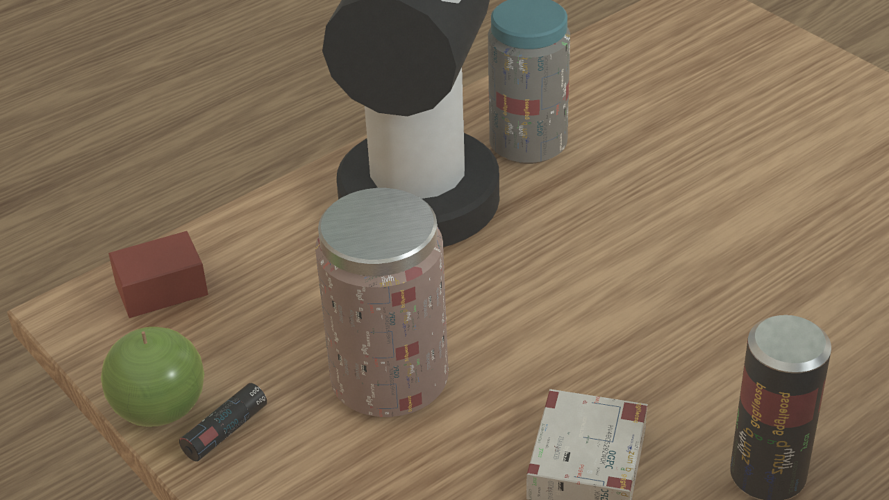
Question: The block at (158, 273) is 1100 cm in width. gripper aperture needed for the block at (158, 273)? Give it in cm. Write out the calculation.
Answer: 1100 cm can't be right, so I'll go by the picture.
Distance from the camera ~ 118.1 cm
Edge pixels: (117, 286), (201, 262)
Size in pixels = sqrt((201 - 117)**2 + (286 - 262)**2) = 87 px
Focal length ~ 1490 px
Actual size = distance from the camera * size in pixels / focal length = 118.1 * 87 / 1490 = 6.9 cm
